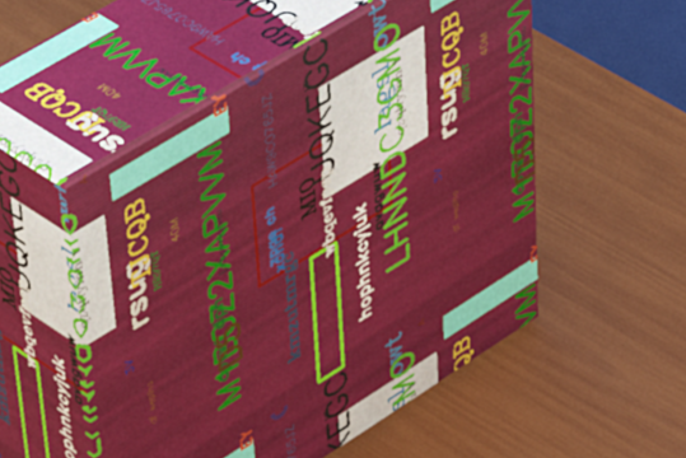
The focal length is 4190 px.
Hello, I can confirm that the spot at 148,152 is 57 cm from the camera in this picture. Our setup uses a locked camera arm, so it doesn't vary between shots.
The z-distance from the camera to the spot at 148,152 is 57 cm.
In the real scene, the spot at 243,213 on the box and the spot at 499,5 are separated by 5.2 cm, point to point.
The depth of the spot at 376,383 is 63.1 cm.
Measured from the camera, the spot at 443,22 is 60.4 cm away.
